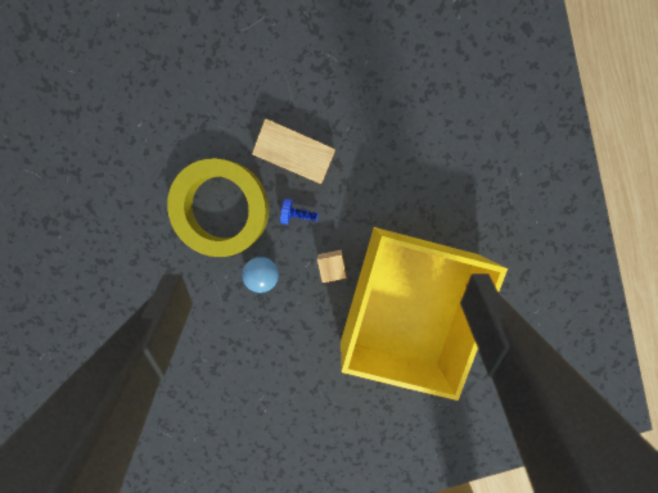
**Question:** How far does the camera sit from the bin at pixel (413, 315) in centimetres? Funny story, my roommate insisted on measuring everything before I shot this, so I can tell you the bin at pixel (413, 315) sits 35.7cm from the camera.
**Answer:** 35.7cm

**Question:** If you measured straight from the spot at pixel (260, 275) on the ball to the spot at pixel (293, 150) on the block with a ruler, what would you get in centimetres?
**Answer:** 12cm

